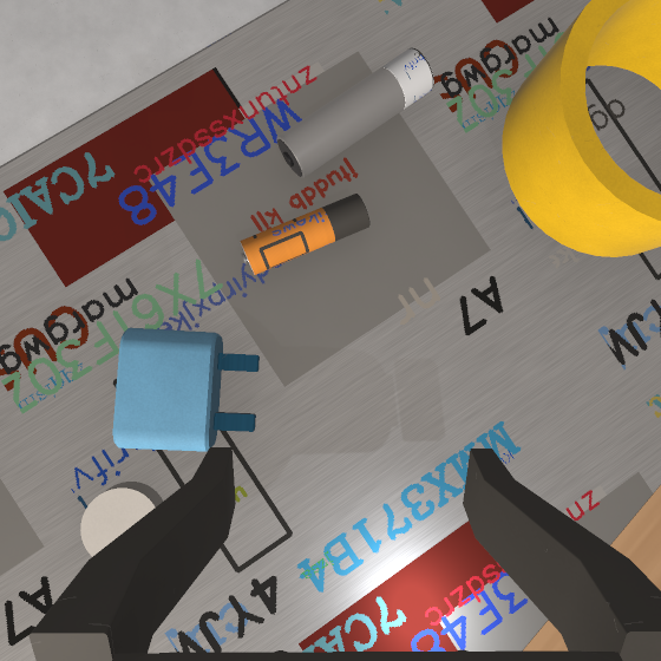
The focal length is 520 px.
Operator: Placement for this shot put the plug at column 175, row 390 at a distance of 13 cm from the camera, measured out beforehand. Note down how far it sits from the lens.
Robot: 13 cm
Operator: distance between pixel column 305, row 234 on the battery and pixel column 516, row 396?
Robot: about 8 cm
